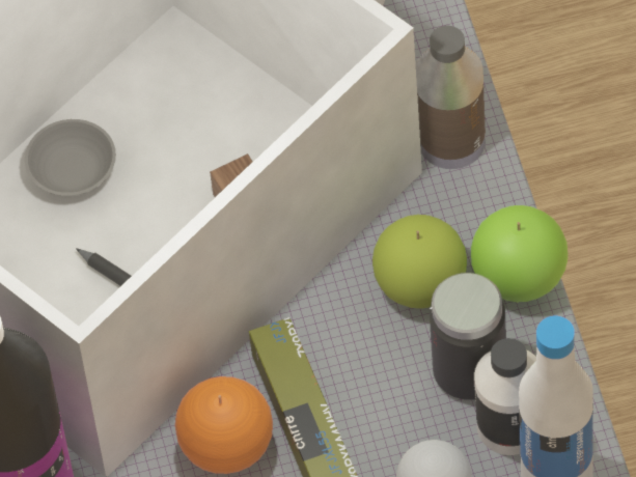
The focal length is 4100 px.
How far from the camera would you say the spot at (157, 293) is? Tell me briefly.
331 cm.
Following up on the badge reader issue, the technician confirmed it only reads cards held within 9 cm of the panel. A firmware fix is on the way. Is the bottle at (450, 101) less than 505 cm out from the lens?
yes
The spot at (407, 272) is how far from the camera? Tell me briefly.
That's 346 cm.
